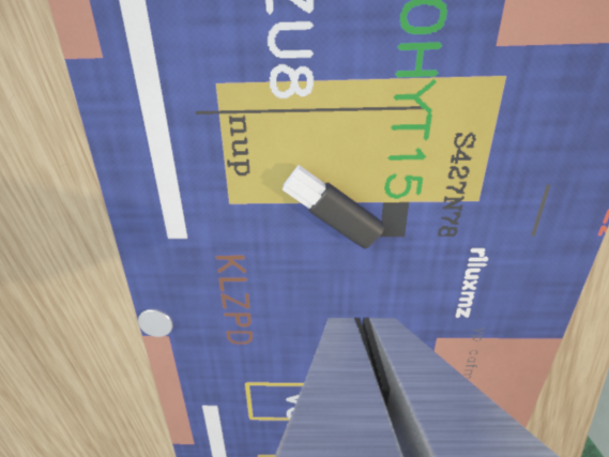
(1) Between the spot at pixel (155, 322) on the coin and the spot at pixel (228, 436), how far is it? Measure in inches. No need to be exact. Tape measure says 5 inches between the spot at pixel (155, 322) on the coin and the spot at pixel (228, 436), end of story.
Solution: 5 inches
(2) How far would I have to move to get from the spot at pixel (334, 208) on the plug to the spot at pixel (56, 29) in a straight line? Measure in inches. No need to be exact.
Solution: 6 inches
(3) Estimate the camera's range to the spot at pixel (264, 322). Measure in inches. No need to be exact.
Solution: 9 inches
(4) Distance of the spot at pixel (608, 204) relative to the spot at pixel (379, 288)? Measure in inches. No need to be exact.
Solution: 5 inches
